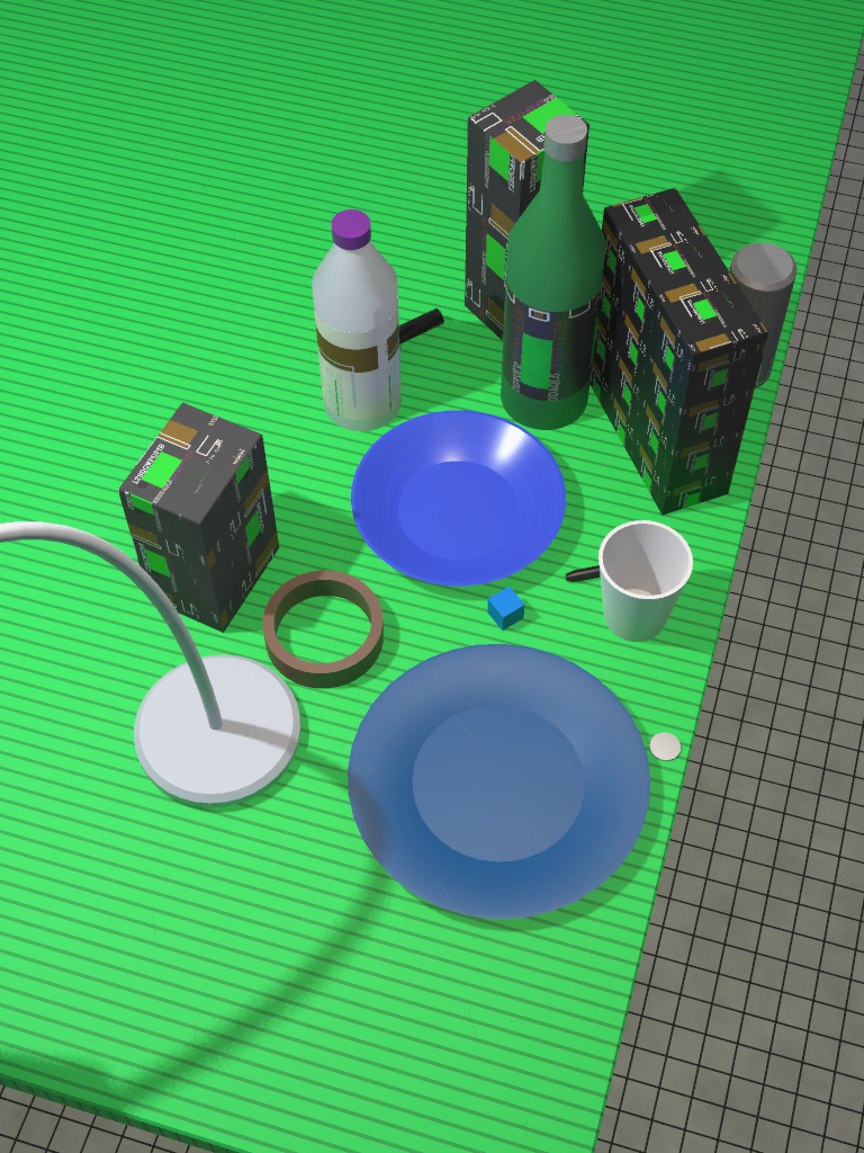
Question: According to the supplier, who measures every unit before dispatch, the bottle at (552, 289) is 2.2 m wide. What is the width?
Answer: About 0.07 m, going by the photo. Is 2.2 m a typo?

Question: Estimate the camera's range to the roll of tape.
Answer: Somewhere near 1.31 m.

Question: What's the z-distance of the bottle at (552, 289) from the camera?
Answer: The depth is 1.26 m.

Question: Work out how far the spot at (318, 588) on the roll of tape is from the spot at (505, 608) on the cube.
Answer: Close to 0.15 m.

